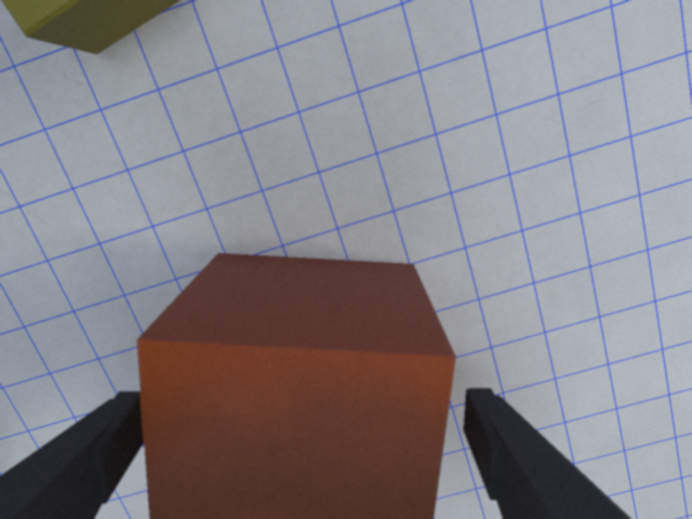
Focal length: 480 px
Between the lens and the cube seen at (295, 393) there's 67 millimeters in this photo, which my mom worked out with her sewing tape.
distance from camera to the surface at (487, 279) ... 108 millimeters.
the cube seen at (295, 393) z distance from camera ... 67 millimeters.
